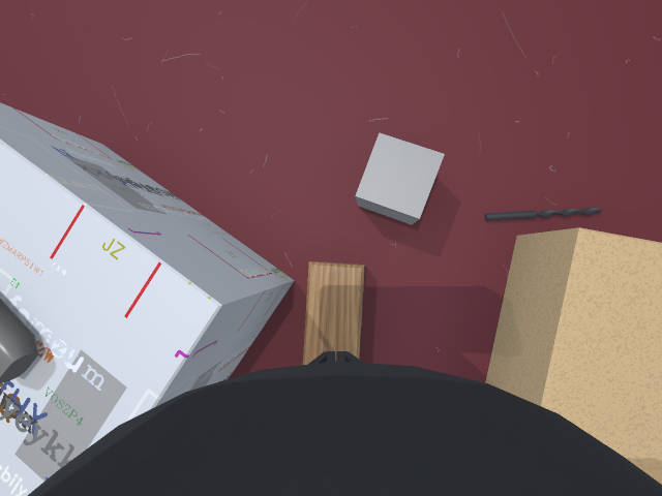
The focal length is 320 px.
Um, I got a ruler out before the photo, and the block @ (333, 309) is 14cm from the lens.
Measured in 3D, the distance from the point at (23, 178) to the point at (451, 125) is 16cm.
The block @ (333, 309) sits 14cm from the camera.
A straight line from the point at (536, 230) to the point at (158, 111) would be 19cm long.
